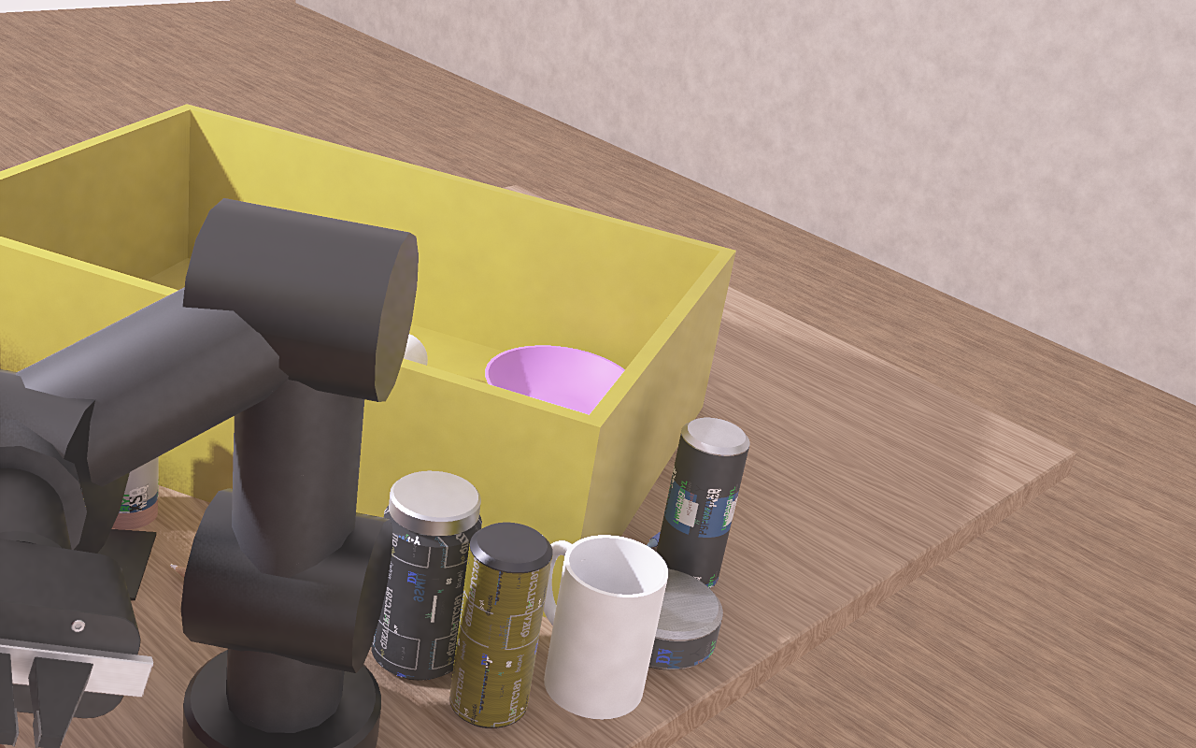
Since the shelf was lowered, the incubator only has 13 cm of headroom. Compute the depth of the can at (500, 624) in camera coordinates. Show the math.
Actual span ≈ 5.1 cm
Endpoints: (459, 619), (539, 631)
Span in pixels = √((539 − 459)² + (631 − 619)²) = 81 px
Focal length ≈ 1360 px
Depth = focal length × actual span / span in pixels = 1360 × 5.1 / 81 = 85.6 cm
